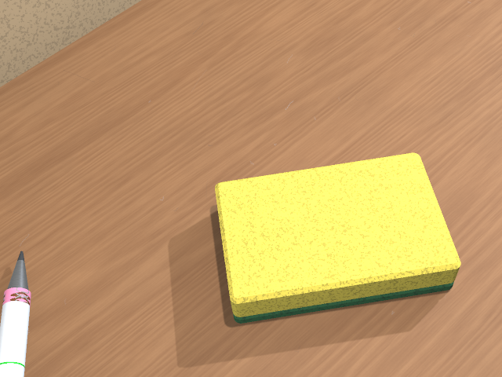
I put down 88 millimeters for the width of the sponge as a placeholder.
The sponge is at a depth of 319 millimeters.
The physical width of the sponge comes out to 73 millimeters.
